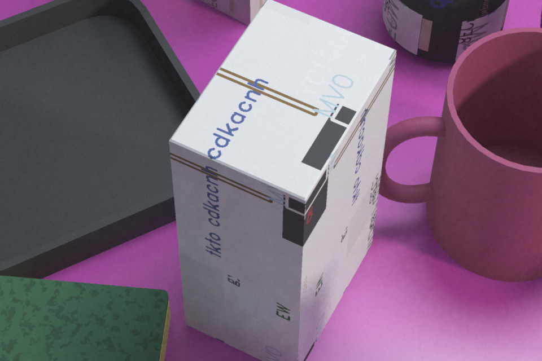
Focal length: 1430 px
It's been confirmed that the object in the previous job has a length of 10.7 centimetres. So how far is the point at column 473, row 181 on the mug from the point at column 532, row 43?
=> around 8.2 centimetres
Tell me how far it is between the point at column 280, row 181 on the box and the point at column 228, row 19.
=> around 28.3 centimetres
